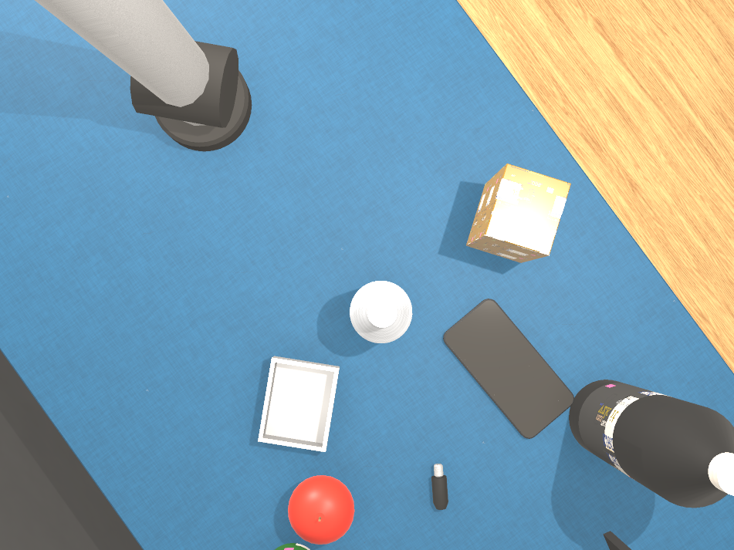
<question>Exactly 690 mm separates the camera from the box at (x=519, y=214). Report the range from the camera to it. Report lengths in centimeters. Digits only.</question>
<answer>69</answer>
